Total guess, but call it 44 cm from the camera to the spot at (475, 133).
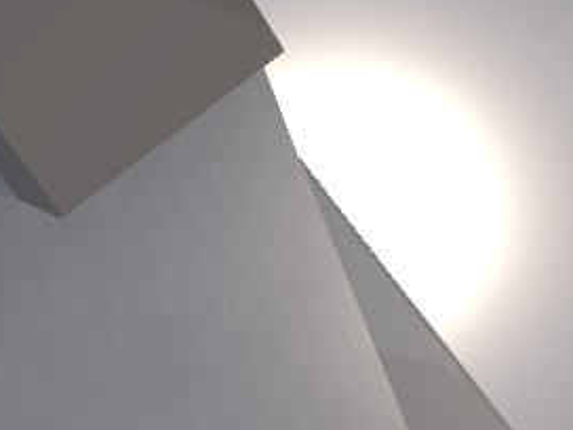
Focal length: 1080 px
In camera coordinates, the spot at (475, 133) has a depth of 106.4 cm.
